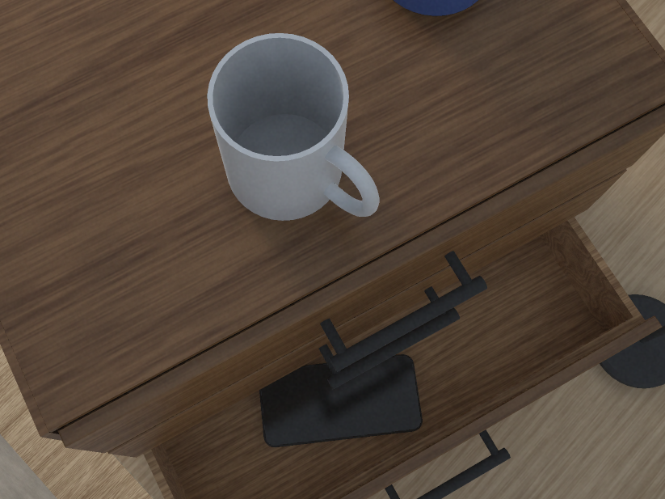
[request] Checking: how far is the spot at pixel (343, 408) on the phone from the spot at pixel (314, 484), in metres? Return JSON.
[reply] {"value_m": 0.079}
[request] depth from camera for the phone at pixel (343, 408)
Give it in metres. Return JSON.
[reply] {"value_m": 0.808}
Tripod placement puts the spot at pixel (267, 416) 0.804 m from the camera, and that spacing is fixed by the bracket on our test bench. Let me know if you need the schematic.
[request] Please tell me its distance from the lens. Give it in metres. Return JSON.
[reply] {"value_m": 0.804}
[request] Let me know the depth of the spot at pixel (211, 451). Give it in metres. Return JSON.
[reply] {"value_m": 0.801}
